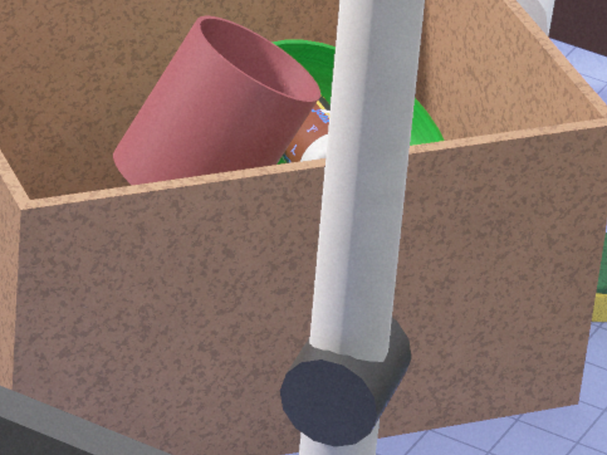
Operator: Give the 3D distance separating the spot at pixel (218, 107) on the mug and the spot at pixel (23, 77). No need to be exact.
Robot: 1 ft
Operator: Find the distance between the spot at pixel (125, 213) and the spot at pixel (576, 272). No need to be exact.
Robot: 1 ft
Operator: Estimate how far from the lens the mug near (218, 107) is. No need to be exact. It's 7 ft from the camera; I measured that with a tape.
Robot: 7 ft
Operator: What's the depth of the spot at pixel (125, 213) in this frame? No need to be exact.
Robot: 7 ft
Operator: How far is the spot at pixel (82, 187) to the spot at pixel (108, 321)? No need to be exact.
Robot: 1 ft
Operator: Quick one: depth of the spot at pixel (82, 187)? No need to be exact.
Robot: 8 ft
